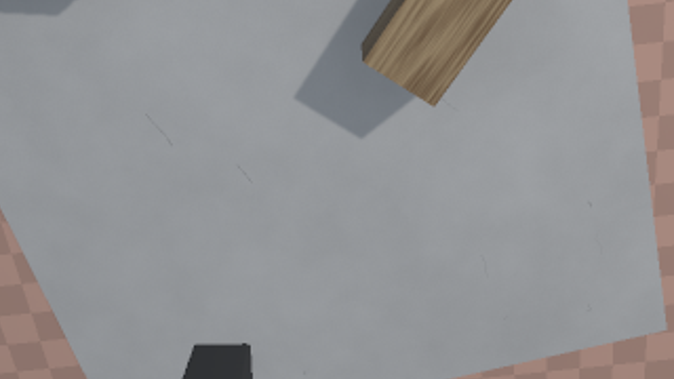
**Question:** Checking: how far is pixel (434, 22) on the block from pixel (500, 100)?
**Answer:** Somewhere around 58 mm.

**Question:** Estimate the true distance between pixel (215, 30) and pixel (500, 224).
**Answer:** Roughly 155 mm.

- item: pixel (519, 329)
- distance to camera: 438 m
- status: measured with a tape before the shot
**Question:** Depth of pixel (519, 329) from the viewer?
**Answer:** It looks closer to 438 mm, so I'd double-check that 438 m.

